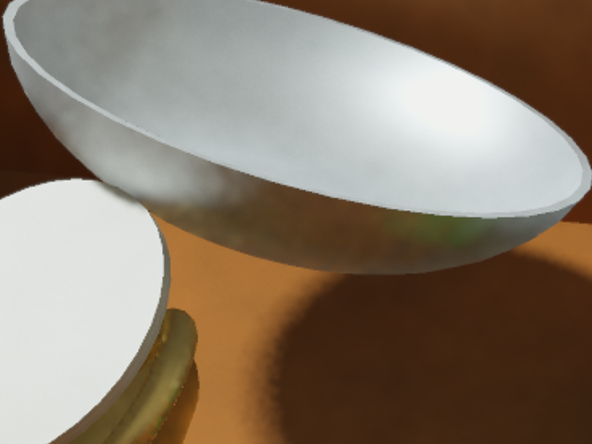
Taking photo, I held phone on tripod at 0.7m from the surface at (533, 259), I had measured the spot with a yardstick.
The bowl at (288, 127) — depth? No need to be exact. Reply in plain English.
That's 0.65m.
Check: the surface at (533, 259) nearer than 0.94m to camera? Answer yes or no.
Yes
